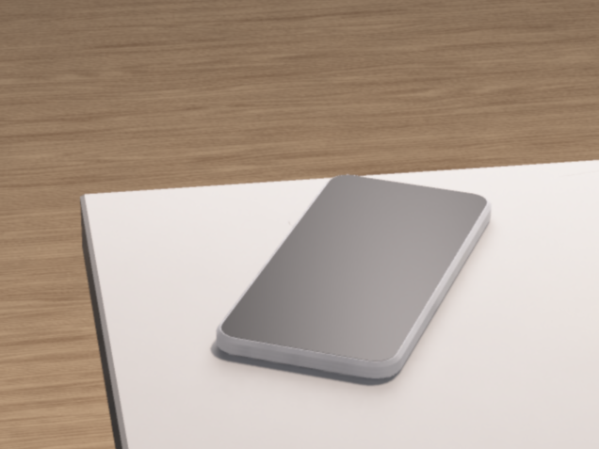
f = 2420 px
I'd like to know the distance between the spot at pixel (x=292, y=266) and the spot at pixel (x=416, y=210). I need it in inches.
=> Close to 3 inches.
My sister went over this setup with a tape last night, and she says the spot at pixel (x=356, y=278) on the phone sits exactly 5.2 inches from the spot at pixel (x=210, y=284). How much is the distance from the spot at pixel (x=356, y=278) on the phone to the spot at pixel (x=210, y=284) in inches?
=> The answer is 5.2 inches.
